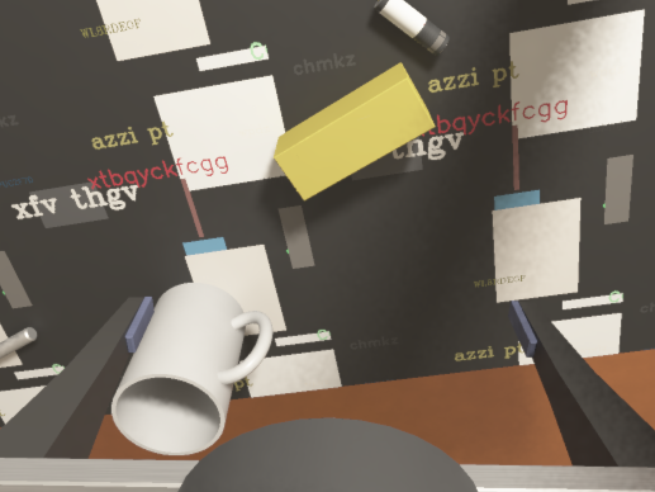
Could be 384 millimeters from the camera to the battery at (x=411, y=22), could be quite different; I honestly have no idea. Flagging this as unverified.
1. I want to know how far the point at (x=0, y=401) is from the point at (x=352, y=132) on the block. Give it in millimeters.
426 millimeters
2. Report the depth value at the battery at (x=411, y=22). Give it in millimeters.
353 millimeters
